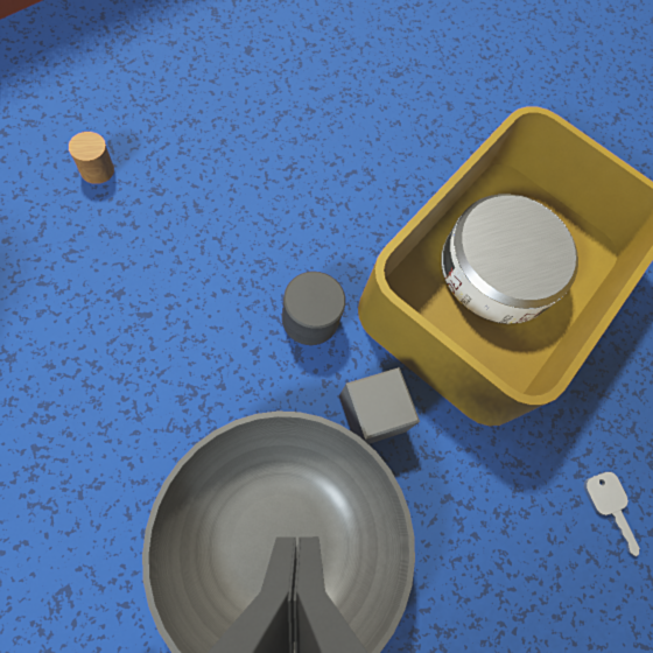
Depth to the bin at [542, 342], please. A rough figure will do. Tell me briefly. Its depth is about 38cm.
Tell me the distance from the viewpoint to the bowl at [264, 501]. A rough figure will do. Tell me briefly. The camera is 32cm from the bowl at [264, 501].
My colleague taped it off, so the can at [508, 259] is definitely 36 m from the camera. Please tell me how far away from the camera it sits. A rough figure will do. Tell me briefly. That 36 m doesn't fit this picture. I'd estimate 36cm.
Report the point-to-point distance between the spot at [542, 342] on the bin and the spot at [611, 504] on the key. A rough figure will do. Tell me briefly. They're about 11cm apart.
